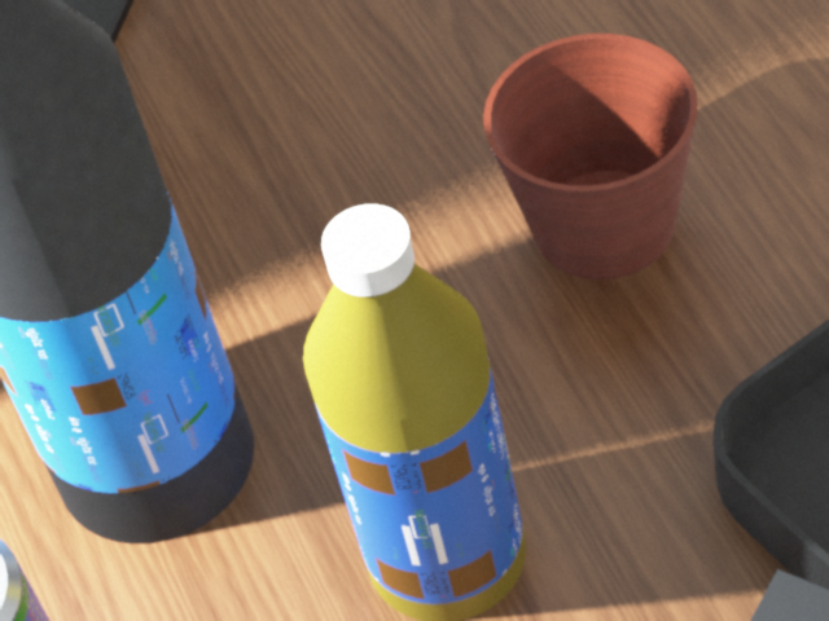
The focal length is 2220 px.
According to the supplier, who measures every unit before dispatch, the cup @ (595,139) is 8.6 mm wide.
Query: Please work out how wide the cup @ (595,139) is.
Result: I think there's been a mix-up: it looks like 8.6cm, not 8.6 mm.
